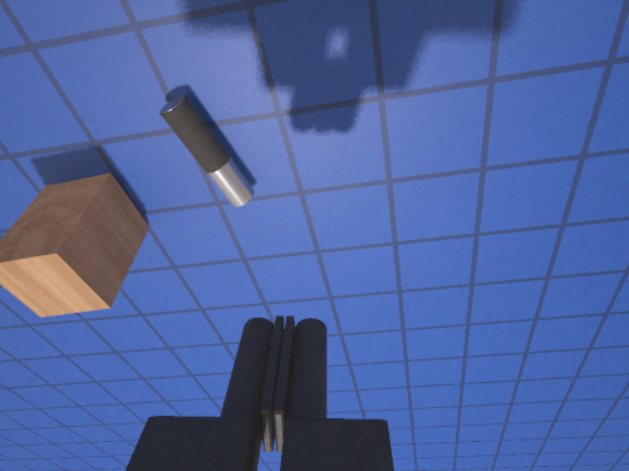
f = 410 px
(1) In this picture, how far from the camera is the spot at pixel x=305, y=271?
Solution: roughly 0.202 meters
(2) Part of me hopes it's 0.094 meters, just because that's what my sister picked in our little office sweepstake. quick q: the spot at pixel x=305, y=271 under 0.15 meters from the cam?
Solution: no
